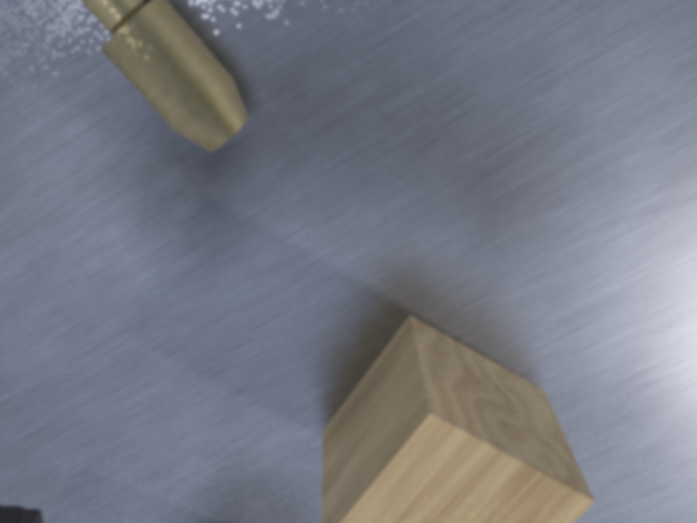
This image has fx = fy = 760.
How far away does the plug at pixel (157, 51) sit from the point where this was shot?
around 4.9 inches
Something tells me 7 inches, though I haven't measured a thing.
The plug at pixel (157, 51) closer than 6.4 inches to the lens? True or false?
true
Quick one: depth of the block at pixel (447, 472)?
around 5.3 inches
